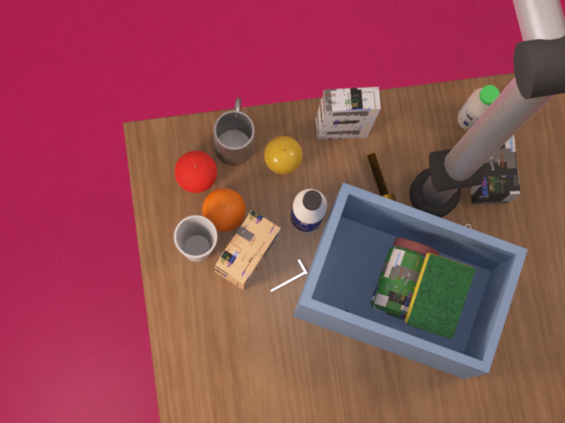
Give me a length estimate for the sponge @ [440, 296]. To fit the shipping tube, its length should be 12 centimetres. It's 11 centimetres long.
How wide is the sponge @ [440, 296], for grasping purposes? I'd say 8 centimetres.
